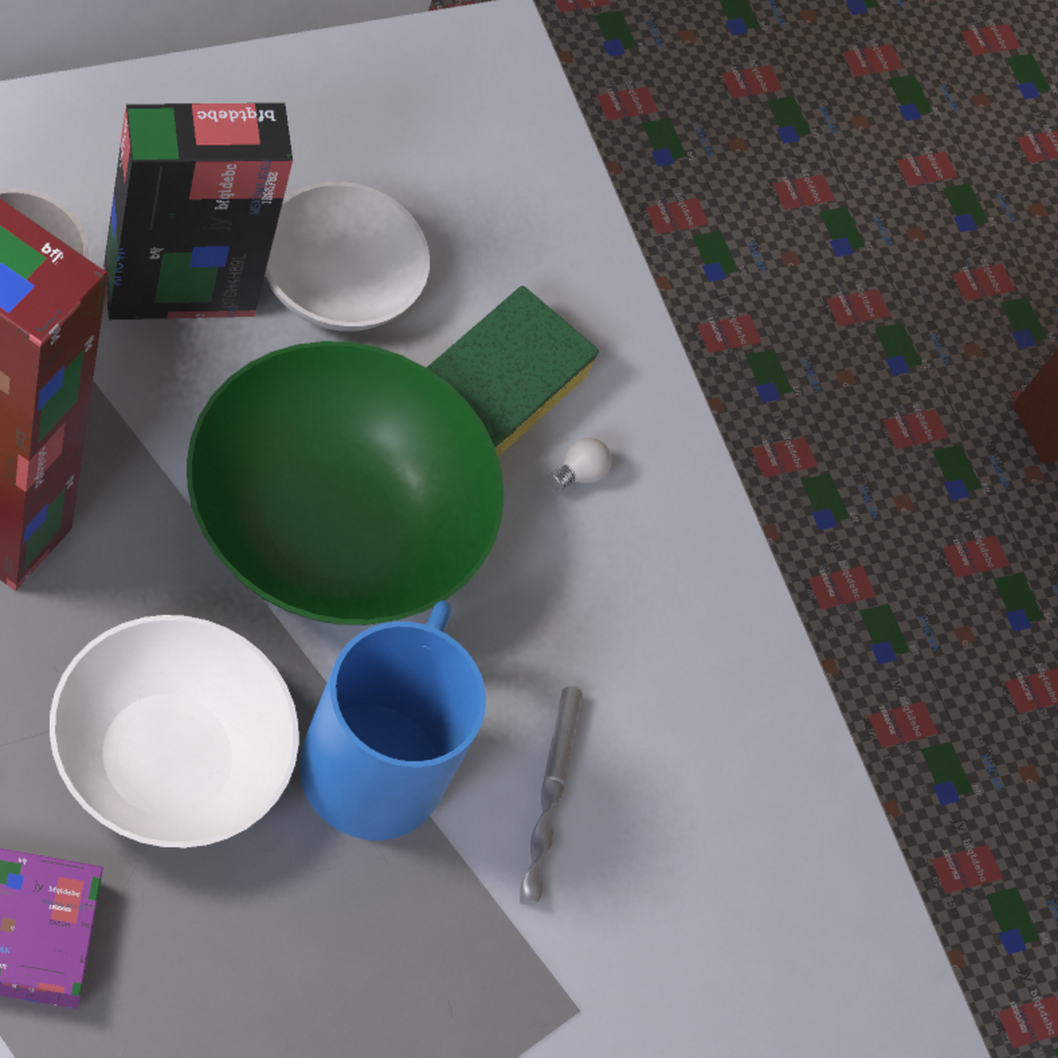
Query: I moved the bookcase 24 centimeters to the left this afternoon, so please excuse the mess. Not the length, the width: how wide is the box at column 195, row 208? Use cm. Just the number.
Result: 9
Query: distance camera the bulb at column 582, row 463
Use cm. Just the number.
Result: 140
